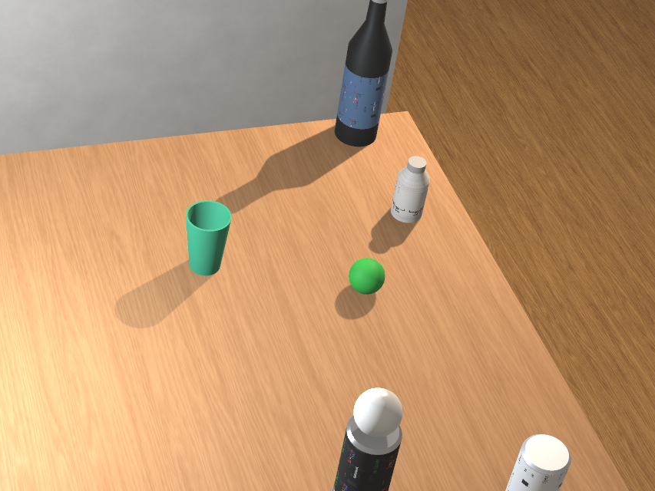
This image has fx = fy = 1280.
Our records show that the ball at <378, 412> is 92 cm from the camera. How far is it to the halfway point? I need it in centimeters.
Going by the figure you gave, it's 46 cm.
